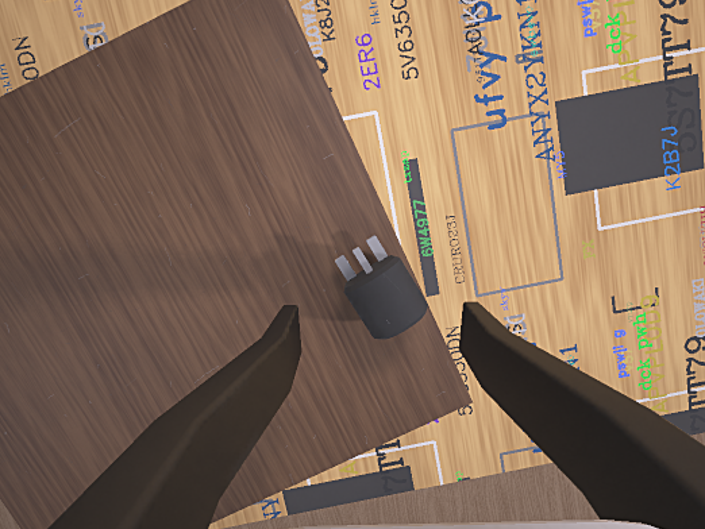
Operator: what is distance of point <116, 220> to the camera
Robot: Around 201 millimetres
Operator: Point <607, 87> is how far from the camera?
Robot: Around 199 millimetres
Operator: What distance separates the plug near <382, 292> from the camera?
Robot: Around 161 millimetres
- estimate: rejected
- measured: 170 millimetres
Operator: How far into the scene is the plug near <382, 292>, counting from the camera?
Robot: 170 millimetres
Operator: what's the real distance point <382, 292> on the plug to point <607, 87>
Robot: Around 201 millimetres
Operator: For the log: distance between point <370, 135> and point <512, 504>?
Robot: Around 1432 millimetres
